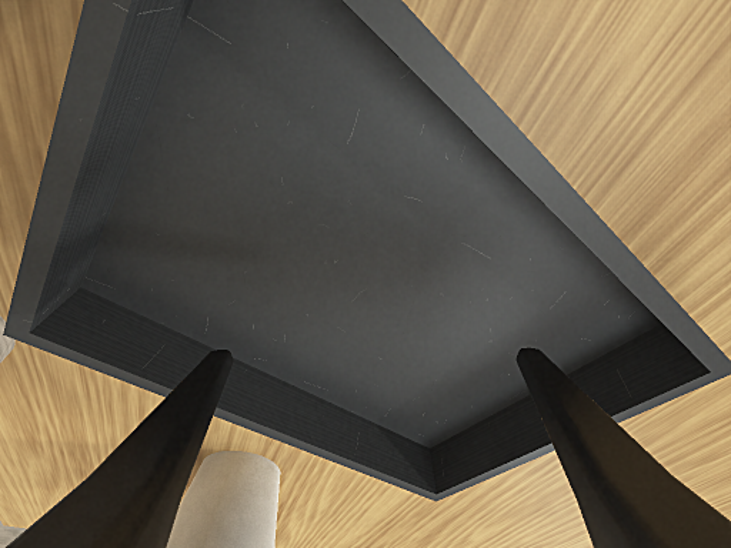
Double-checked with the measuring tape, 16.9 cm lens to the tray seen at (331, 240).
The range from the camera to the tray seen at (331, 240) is 16.9 cm.
